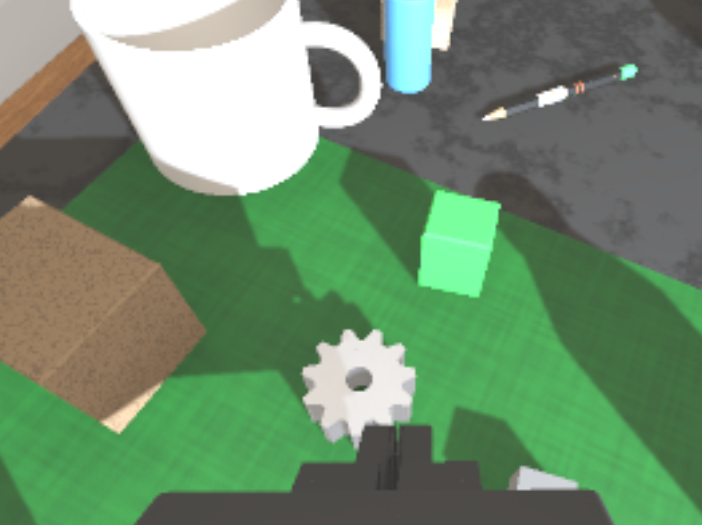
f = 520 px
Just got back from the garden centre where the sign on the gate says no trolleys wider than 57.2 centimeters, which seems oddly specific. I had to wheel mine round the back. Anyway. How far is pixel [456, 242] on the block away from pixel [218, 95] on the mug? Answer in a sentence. The distance from pixel [456, 242] on the block to pixel [218, 95] on the mug is 11.7 centimeters.
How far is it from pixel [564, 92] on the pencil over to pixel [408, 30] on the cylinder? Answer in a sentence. The segment joining pixel [564, 92] on the pencil and pixel [408, 30] on the cylinder has a length of 10.1 centimeters.
